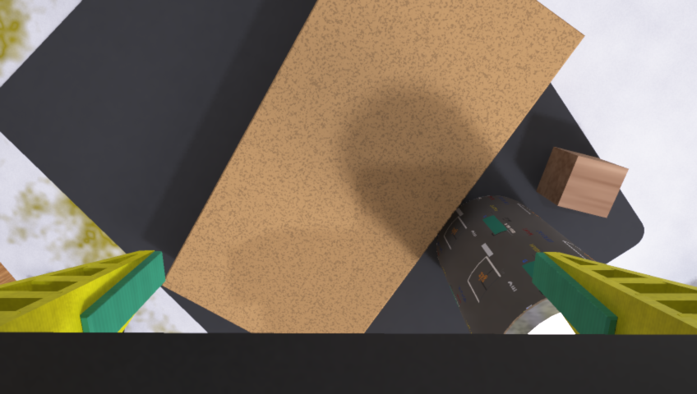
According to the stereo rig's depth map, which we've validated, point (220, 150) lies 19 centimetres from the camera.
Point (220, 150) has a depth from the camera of 19 centimetres.
